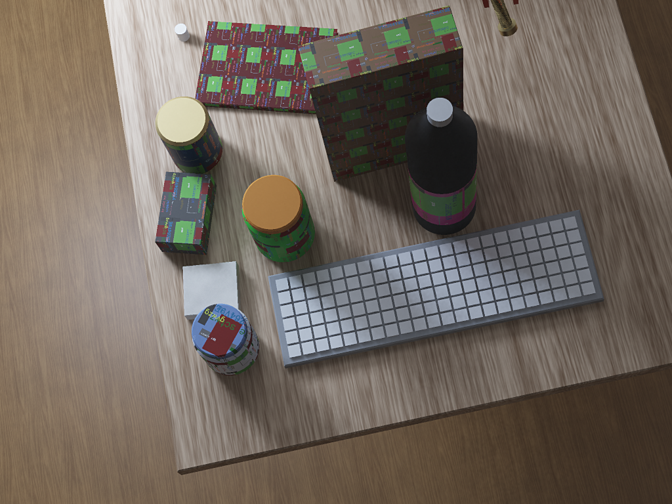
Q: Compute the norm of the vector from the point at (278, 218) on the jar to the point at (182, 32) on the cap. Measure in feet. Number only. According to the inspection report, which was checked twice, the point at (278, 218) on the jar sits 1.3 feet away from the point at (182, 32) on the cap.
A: 1.3
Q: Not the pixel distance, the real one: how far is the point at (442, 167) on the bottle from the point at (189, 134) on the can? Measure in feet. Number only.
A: 1.3
